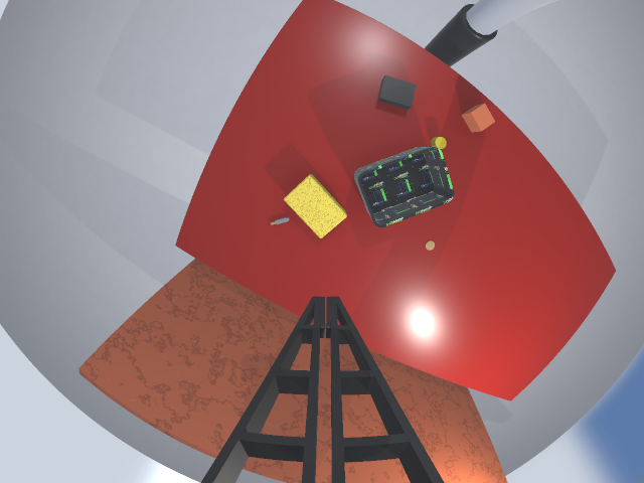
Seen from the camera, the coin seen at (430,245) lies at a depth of 51.8 cm.
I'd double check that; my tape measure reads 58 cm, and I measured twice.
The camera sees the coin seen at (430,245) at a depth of 58 cm.
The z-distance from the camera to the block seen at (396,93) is 45.1 cm.
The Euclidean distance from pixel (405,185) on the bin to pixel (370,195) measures 7.7 cm.
